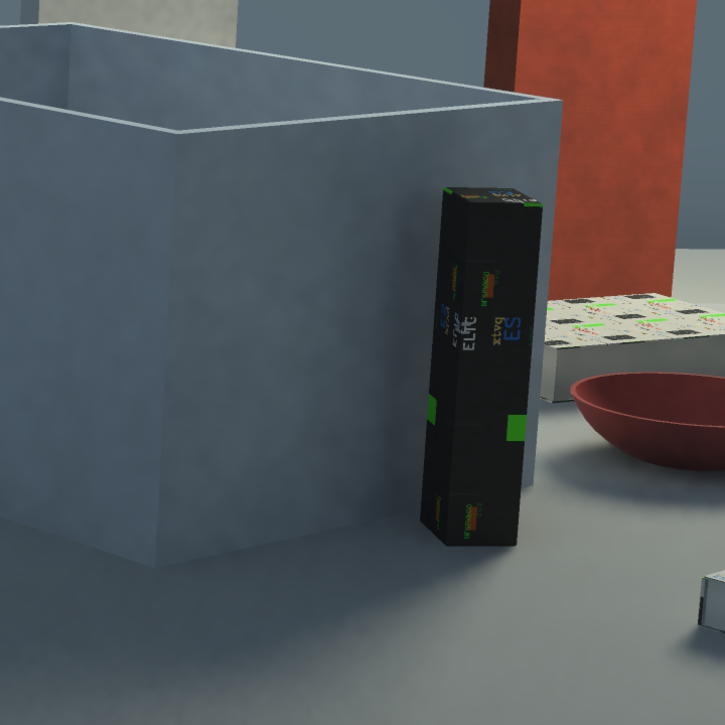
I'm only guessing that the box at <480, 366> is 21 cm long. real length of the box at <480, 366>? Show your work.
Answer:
Depth ≈ 163.0 cm
Endpoints: (468, 545), (493, 189)
Span in the image = √((493 - 468)² + (545 - 189)²) = 357 px
Focal length ≈ 3130 px
Physical span = depth × span in the image / focal length = 163.0 × 357 / 3130 = 18.6 cm
